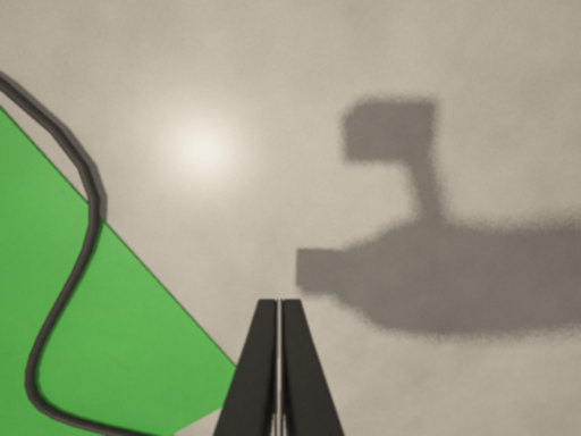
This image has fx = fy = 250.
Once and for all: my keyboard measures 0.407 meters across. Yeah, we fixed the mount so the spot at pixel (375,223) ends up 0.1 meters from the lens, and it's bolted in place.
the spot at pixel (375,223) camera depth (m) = 0.1
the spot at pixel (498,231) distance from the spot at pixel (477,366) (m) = 0.067
